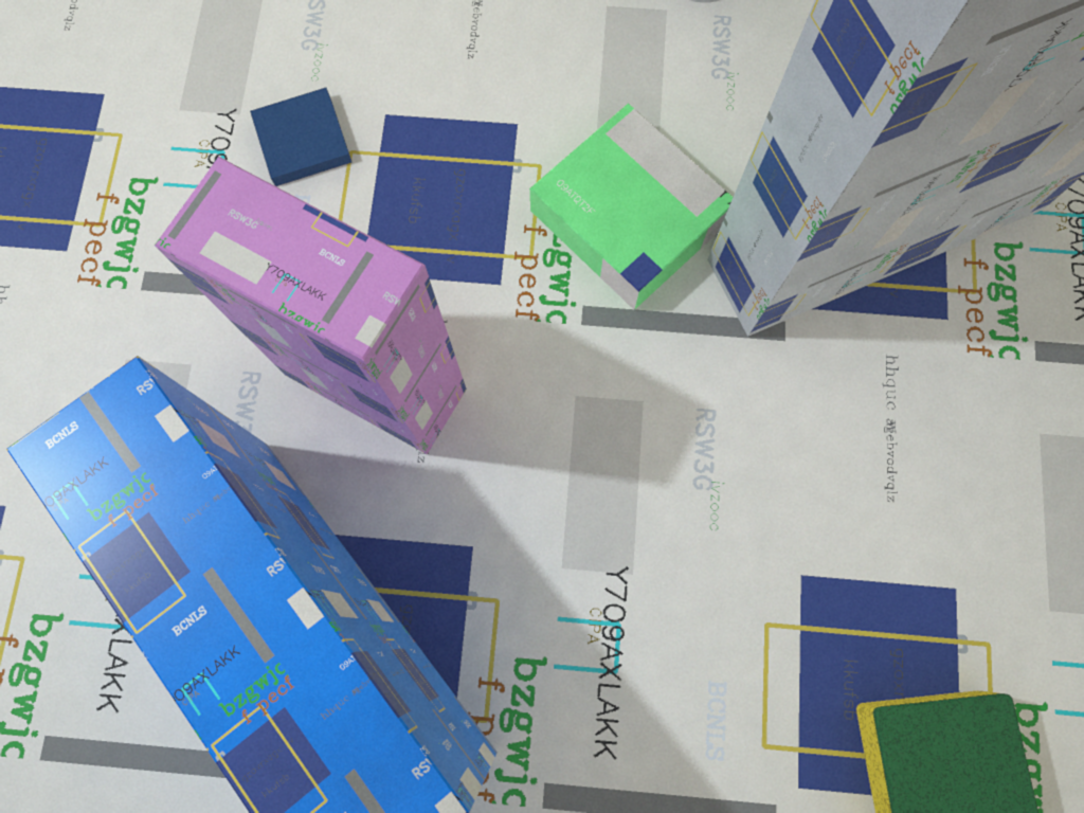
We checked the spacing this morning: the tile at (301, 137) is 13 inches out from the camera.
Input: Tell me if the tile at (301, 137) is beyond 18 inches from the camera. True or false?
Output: False
